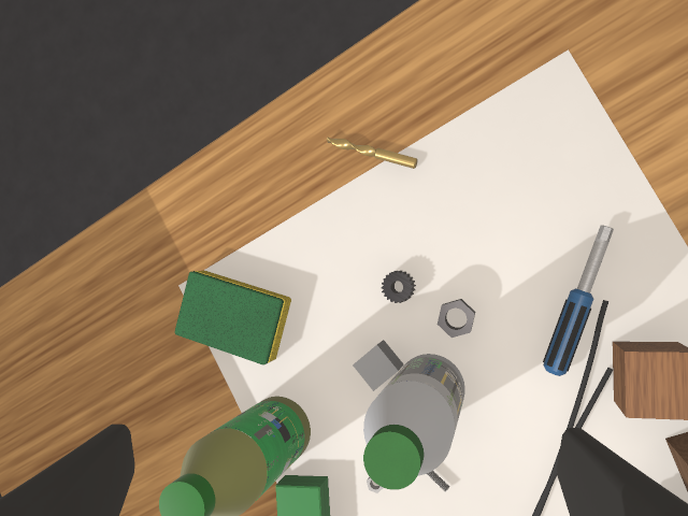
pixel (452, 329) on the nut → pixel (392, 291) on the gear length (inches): 2.1
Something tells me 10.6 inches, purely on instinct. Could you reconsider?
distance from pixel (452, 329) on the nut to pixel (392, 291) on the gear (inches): 2.1
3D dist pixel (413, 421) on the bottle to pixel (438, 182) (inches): 8
